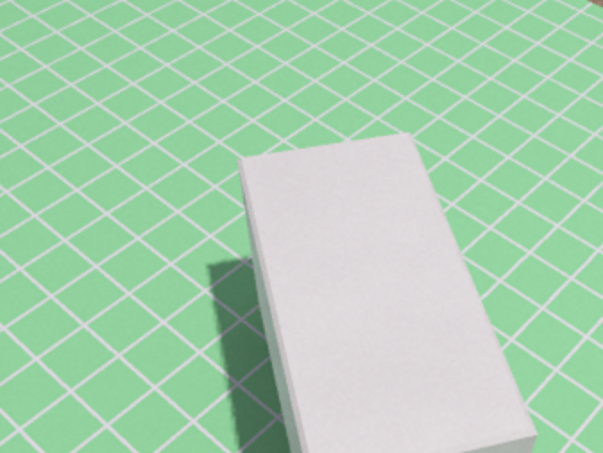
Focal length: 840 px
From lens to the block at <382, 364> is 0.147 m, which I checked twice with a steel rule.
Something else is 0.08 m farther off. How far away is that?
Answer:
That comes to 0.227 m.
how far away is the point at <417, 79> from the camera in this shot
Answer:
0.289 m.
